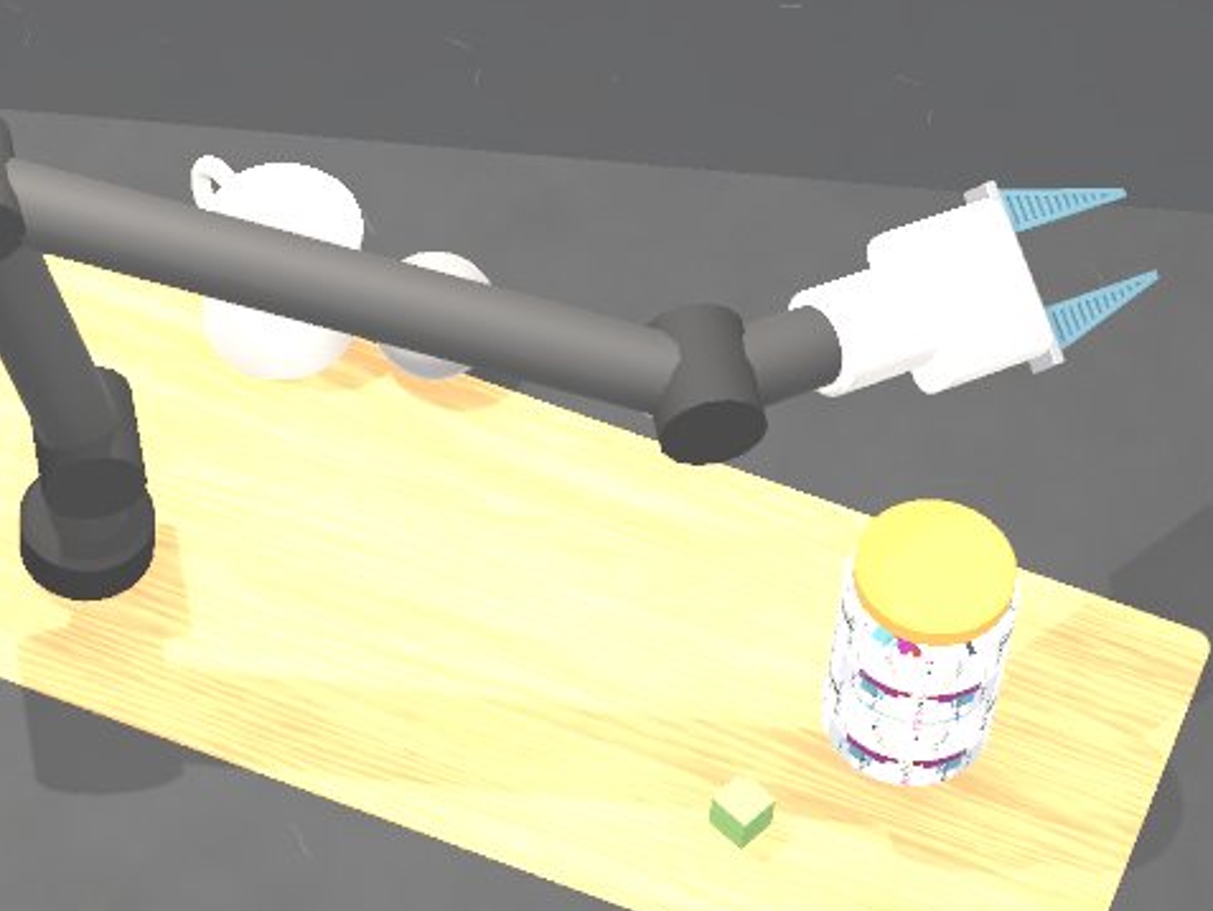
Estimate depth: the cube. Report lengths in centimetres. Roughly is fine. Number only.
302
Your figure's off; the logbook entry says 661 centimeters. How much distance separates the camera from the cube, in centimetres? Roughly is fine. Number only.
661
